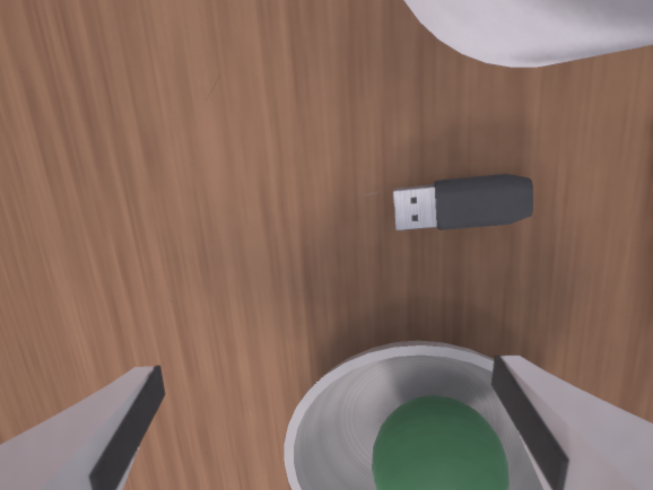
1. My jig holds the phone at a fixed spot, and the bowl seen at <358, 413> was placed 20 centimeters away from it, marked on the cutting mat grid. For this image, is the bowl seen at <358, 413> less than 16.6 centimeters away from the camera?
no
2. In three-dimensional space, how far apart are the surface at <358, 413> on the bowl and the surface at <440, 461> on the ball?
about 5.7 centimeters
